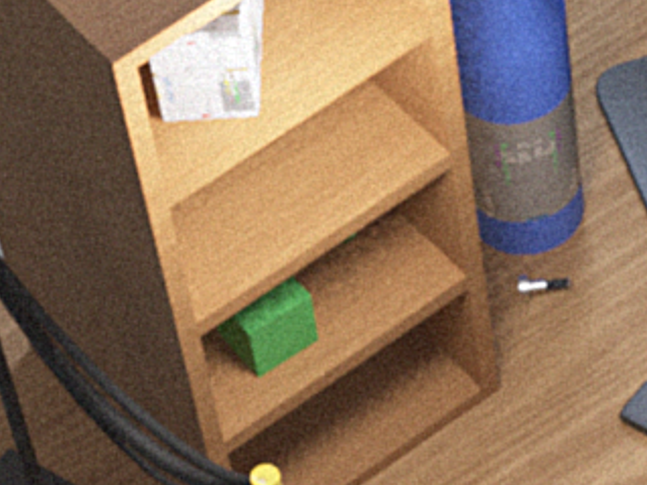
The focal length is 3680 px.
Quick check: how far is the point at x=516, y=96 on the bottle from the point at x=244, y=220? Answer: 0.27 m
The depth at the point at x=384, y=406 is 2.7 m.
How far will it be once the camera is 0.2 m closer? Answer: 2.5 m
